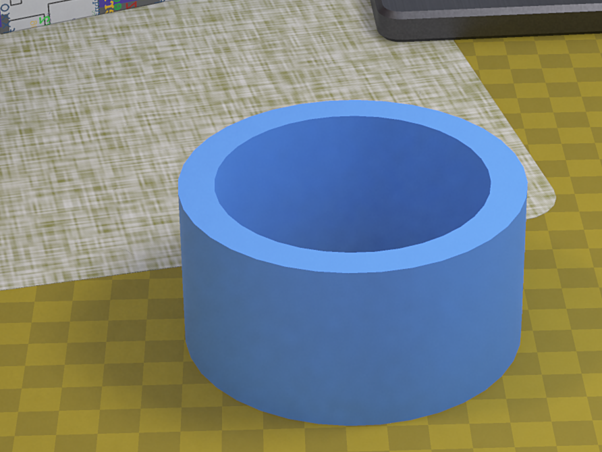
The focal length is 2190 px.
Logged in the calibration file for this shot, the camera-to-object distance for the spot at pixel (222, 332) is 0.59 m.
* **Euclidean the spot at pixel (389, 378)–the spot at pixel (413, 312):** 0.02 m
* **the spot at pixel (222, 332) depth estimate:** 0.59 m
